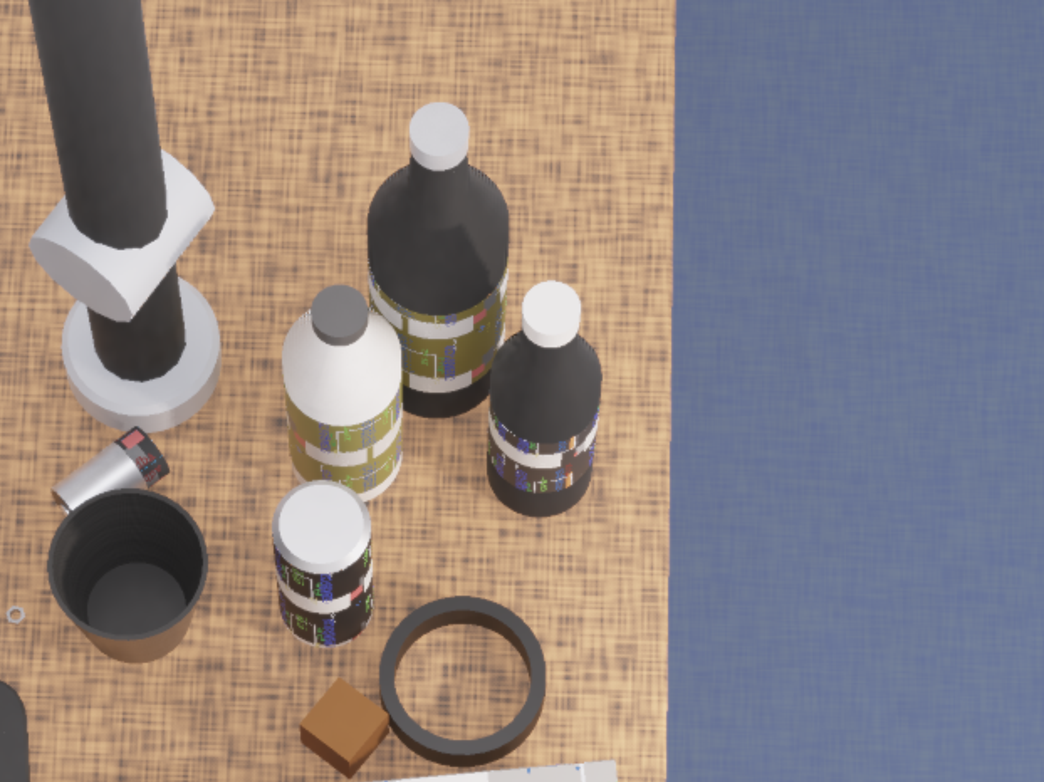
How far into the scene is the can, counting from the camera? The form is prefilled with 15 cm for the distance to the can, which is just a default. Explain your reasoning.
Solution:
Actual size ~ 5.1 cm
Opposite edges: (276, 566), (371, 561)
Apparent size = sqrt((371 - 276)**2 + (566 - 561)**2) = 95 px
Focal length ~ 4190 px
Distance = focal length * actual size / apparent size = 4190 * 5.1 / 95 = 224.9 cm
